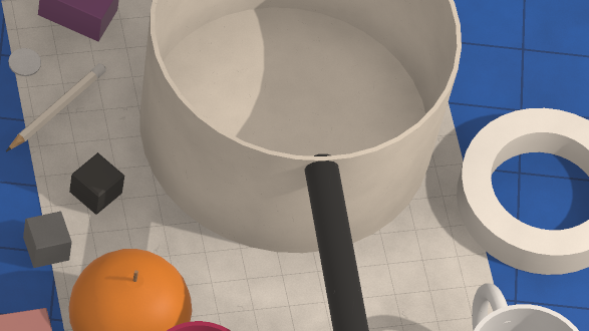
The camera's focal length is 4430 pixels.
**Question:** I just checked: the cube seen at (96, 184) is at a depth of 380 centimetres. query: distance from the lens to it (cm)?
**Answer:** 380

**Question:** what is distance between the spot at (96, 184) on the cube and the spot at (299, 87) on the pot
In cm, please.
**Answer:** 22

